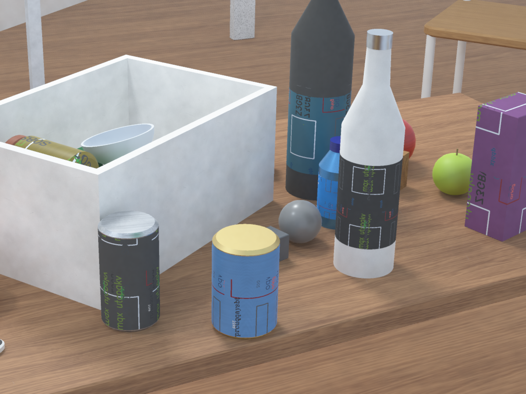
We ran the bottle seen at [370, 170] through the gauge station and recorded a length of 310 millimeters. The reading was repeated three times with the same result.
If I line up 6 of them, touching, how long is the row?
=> Going by the figure you gave, it's 1860 millimeters.
